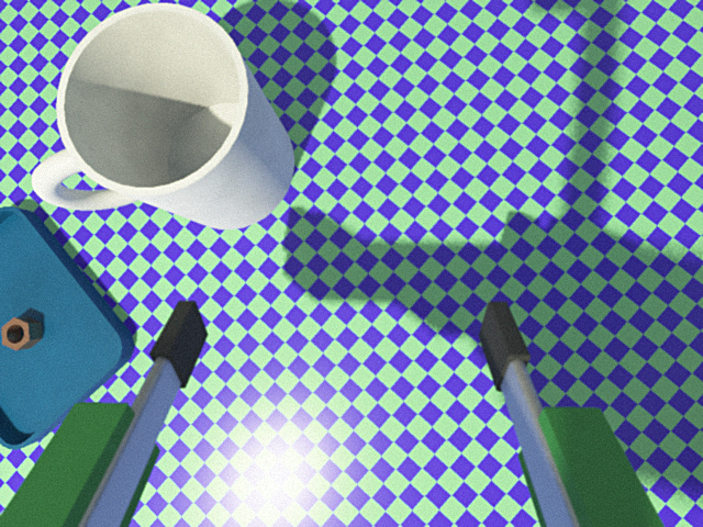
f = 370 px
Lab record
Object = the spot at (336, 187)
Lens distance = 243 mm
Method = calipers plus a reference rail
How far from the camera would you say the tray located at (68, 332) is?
246 mm
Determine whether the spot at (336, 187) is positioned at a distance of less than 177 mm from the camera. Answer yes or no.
No
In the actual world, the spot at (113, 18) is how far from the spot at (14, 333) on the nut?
208 mm
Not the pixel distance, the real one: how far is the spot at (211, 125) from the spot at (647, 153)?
277 mm
